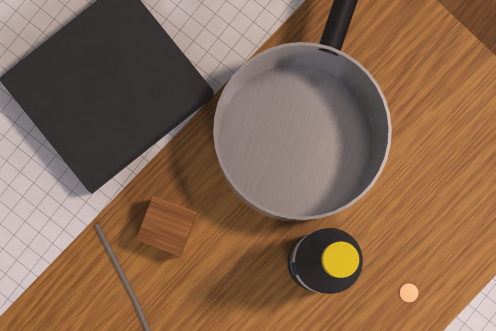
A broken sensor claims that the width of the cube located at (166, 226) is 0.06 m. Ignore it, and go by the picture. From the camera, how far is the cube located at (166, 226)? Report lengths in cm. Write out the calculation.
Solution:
True size ≈ 4.8 cm
Endpoints: (144, 217), (189, 235)
Apparent size = √((189 − 144)² + (235 − 217)²) = 48 px
Focal length ≈ 1190 px
Depth = focal length × true size ÷ apparent size = 1190 × 4.8 ÷ 48 = 119.0 cm
